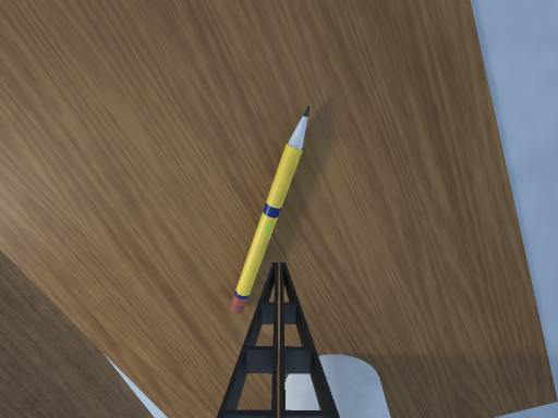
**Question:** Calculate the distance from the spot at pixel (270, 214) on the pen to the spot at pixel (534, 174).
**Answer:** I'd say 15.5cm.

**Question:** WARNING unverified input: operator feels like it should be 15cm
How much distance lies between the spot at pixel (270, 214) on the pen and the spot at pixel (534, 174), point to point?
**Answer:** It's about 15.5cm.

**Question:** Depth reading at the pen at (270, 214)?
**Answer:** 19.4cm, roughly.

